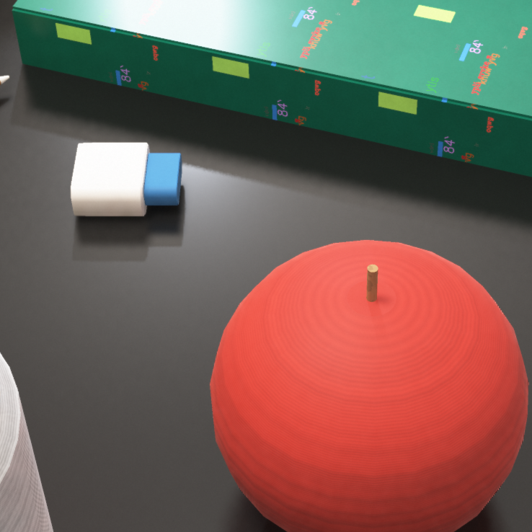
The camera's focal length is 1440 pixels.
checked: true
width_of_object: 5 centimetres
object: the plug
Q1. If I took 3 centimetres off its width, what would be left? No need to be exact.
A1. That would be 2 centimetres.

